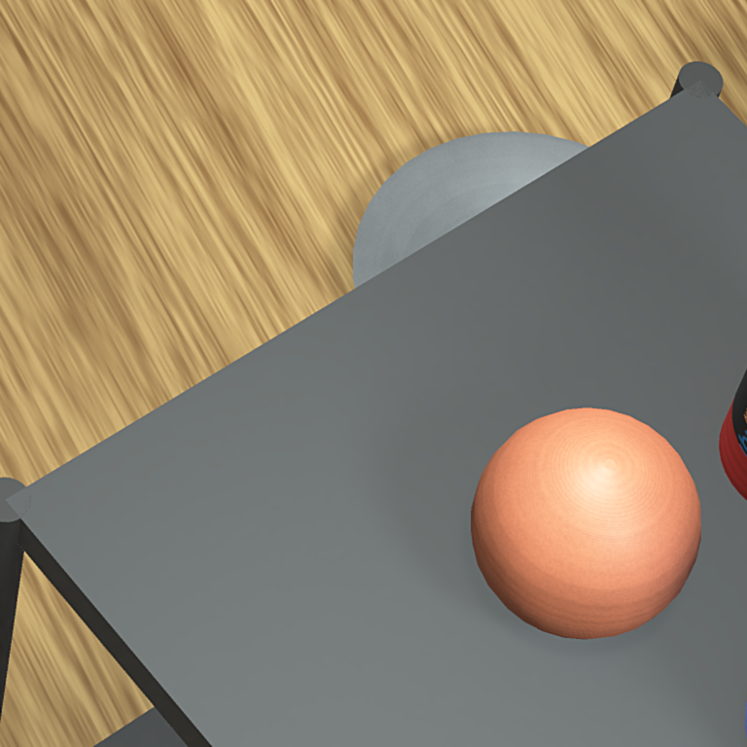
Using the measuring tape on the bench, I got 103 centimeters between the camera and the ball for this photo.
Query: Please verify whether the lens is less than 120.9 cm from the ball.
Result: yes
